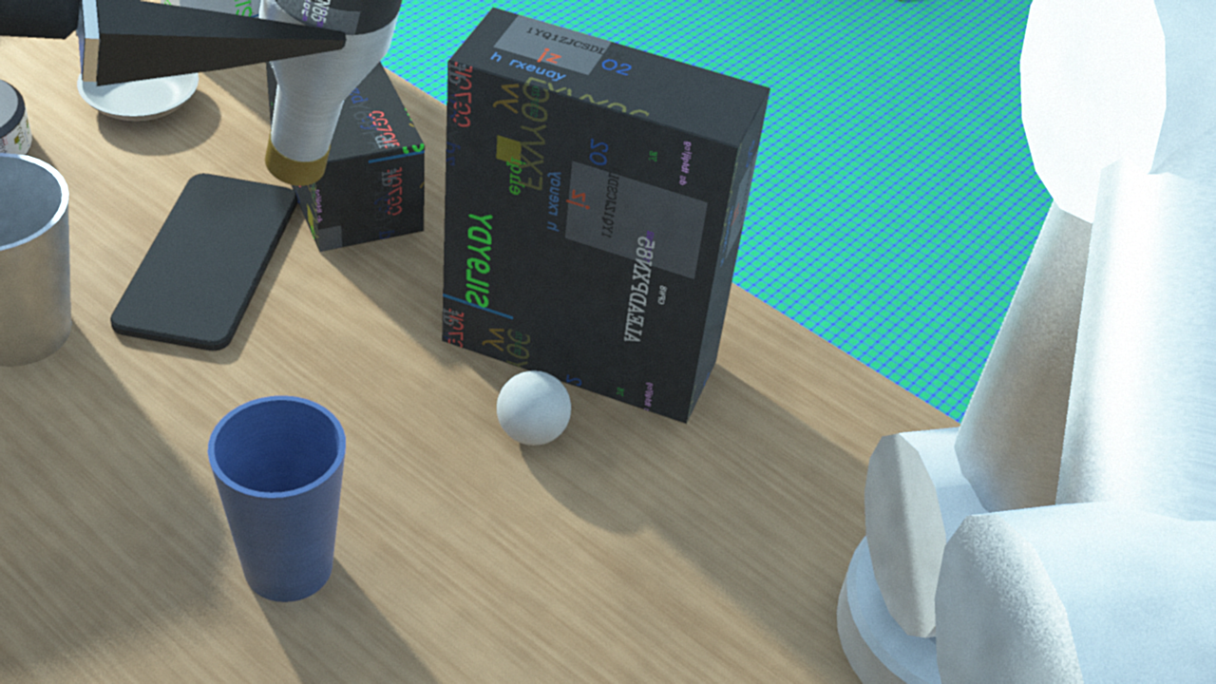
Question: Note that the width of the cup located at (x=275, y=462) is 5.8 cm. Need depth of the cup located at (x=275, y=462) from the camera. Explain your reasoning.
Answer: True size ≈ 5.8 cm (from the question)
Endpoints: (226, 515), (341, 480)
Size in pixels = √((341 − 226)² + (515 − 480)²) = 120 px
Focal length ≈ 1550 px
Depth = focal length × true size ÷ size in pixels = 1550 × 5.8 ÷ 120 = 74.9 cm
